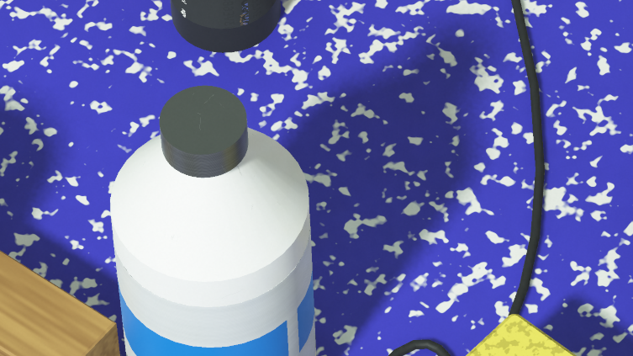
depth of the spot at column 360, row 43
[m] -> 1.6
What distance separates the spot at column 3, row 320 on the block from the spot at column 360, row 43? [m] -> 0.2
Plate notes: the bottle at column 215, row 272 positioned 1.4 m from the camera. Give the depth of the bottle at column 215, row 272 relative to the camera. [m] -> 1.4
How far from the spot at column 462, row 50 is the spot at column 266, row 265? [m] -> 0.2
